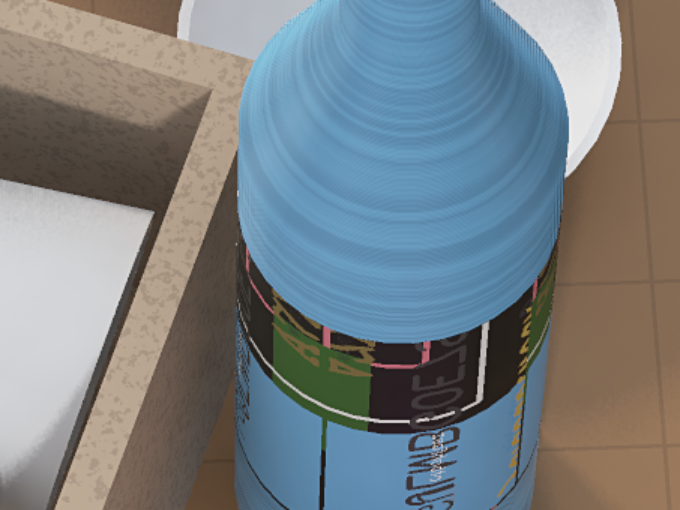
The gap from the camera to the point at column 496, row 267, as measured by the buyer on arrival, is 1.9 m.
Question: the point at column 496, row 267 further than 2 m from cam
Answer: no

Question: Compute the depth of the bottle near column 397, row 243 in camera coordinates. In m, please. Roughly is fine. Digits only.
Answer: 1.9

